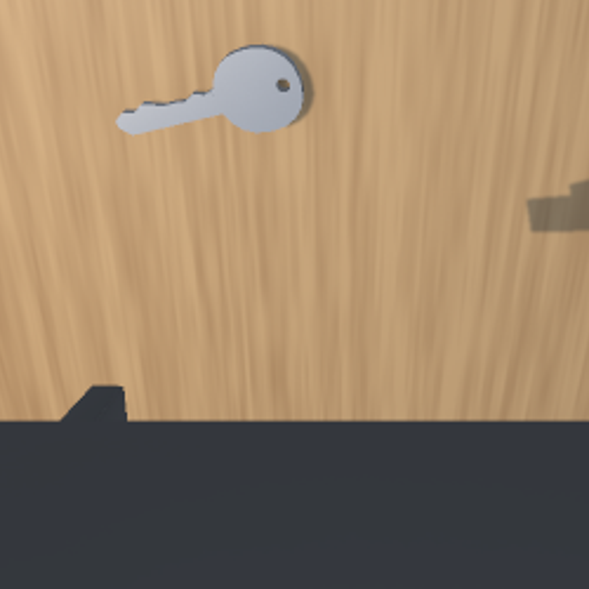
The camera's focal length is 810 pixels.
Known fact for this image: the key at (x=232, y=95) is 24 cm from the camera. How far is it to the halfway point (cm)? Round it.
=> 12 cm
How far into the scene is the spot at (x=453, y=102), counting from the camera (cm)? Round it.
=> 24 cm
